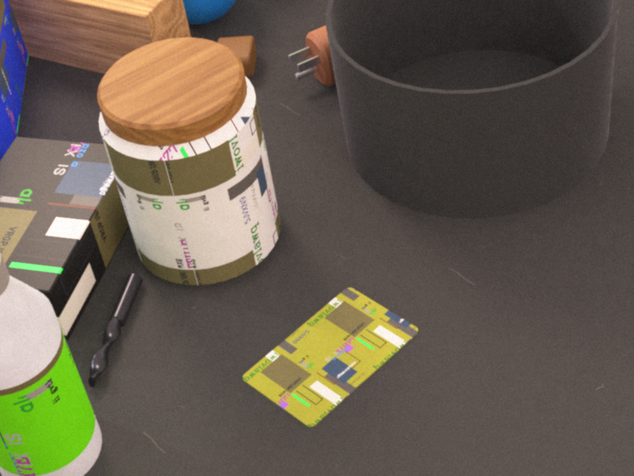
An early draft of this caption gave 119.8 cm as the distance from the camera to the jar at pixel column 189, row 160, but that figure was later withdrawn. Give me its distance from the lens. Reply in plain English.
67.5 cm or so.

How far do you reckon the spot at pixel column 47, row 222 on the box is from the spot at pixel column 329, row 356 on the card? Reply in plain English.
About 18.5 cm apart.

